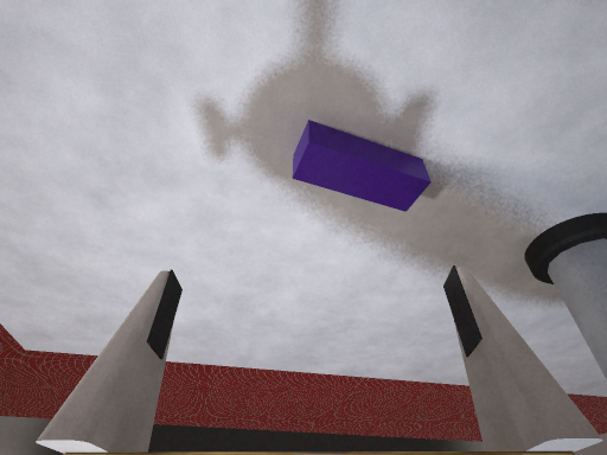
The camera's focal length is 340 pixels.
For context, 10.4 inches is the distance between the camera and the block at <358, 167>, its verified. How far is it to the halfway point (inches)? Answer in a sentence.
Going by the figure you gave, it's 5.2 inches.
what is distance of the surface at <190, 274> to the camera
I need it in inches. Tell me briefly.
16.7 inches from the camera.
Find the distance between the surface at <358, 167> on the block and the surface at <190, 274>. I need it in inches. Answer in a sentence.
It comes to 10.4 inches.
